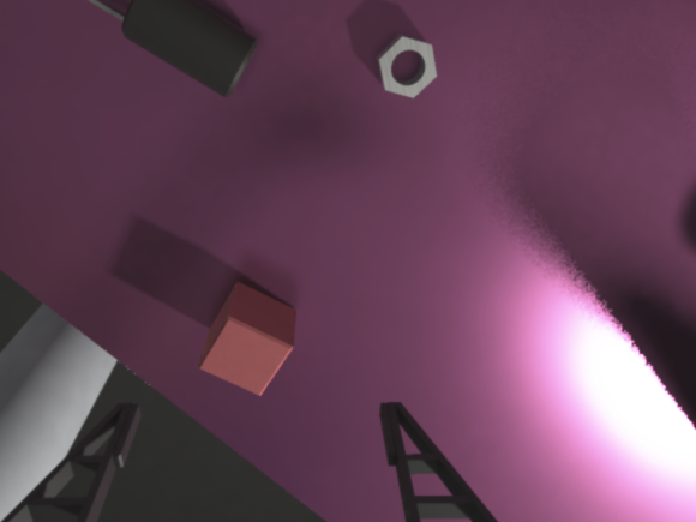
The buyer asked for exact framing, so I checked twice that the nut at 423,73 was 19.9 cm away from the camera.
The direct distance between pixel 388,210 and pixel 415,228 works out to 1.5 cm.
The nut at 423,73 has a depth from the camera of 19.9 cm.
